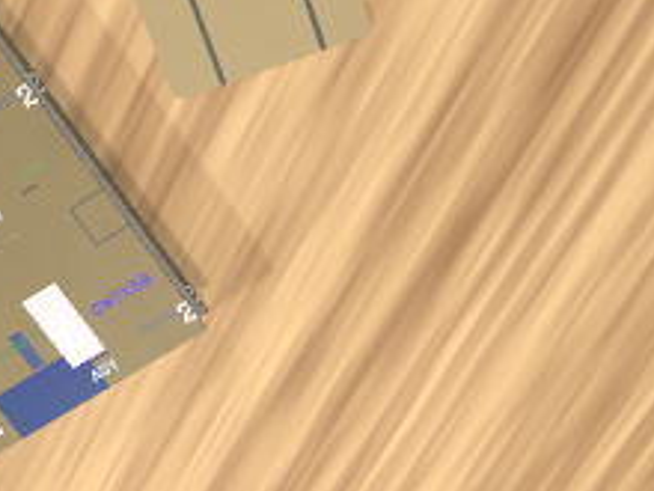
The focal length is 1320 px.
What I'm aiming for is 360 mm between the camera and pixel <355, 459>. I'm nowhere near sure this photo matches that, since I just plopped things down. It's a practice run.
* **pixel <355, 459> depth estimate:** 384 mm
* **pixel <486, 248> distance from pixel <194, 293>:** 80 mm
